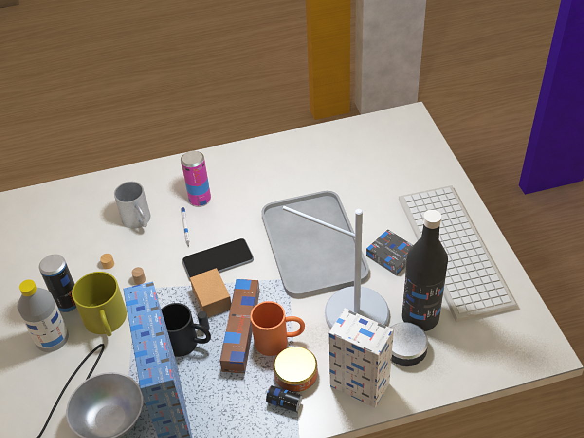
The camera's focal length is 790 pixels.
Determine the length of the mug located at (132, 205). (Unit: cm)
11 cm.
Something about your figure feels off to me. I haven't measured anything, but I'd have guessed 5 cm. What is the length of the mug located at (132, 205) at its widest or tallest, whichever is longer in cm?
11 cm.
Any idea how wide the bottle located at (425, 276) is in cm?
7 cm.
